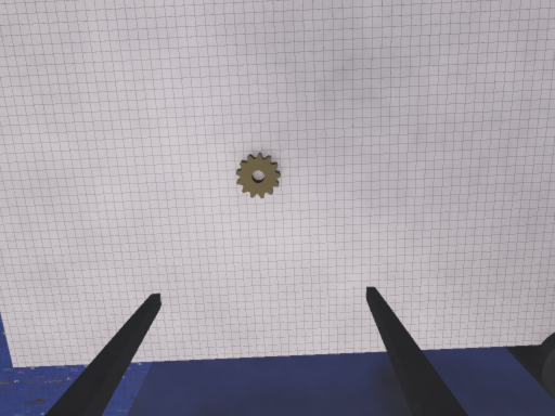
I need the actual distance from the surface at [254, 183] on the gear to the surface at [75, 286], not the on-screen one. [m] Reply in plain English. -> Around 0.224 m.
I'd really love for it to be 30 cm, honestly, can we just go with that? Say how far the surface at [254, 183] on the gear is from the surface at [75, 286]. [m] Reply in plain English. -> Just about 0.224 m.
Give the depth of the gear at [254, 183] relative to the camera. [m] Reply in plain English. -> 0.401 m.
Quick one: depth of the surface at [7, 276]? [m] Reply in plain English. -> Estimated at 0.443 m.
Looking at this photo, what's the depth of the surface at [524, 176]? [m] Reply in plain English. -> Close to 0.417 m.
